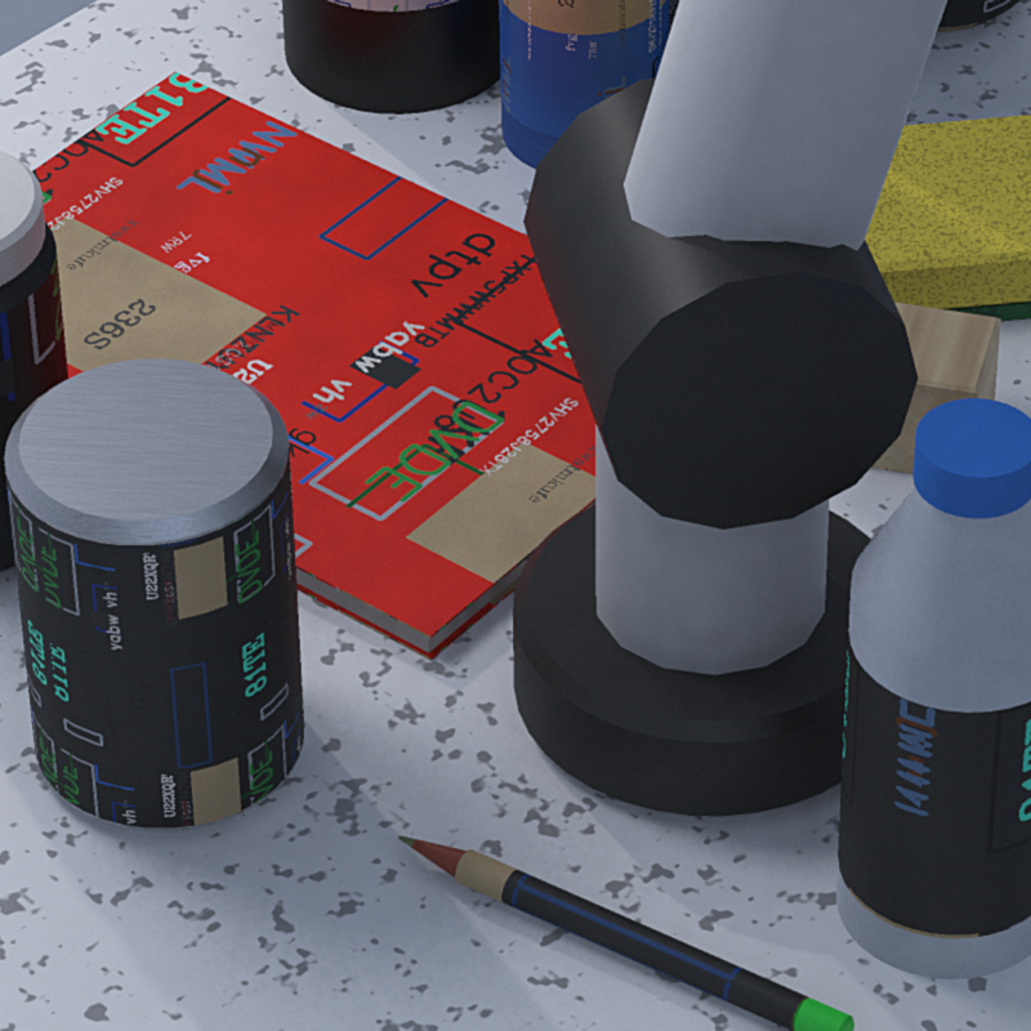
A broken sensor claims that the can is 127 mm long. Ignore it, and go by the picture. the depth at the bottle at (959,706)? Relative to the camera, the bottle at (959,706) sits at a depth of 1155 mm.
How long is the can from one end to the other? The true length of the can, not its pixel size, is 126 mm.
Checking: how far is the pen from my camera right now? The range from the camera to the pen is 1219 mm.
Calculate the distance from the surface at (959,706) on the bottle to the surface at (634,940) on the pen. The distance from the surface at (959,706) on the bottle to the surface at (634,940) on the pen is 118 mm.
